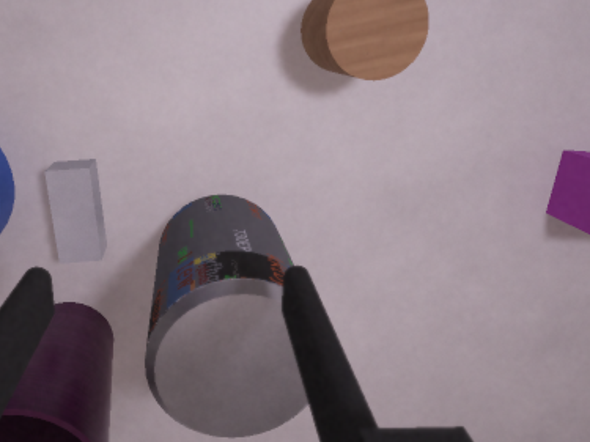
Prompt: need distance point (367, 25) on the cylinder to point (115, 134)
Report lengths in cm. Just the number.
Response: 14.4

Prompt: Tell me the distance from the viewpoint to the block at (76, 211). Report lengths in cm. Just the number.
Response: 24.5

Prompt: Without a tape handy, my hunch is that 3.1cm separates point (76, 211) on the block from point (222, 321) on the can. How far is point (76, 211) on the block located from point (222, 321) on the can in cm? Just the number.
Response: 11.7

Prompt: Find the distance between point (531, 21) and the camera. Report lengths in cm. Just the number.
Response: 28.3

